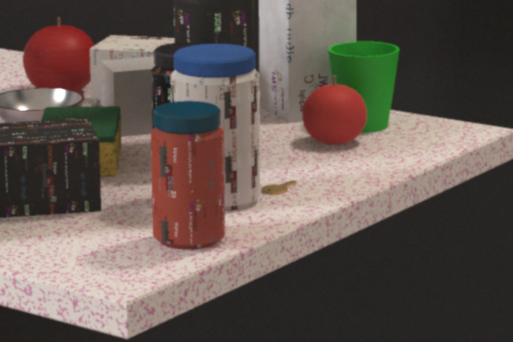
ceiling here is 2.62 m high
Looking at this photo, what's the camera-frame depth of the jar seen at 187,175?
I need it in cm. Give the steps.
Real size ≈ 5.8 cm
Edges: (152, 175), (224, 174)
Size in pixels = √((224 − 152)² + (175 − 174)²) = 72 px
Focal length ≈ 2000 px
Depth = focal length × real size / size in pixels = 2000 × 5.8 / 72 = 161.1 cm
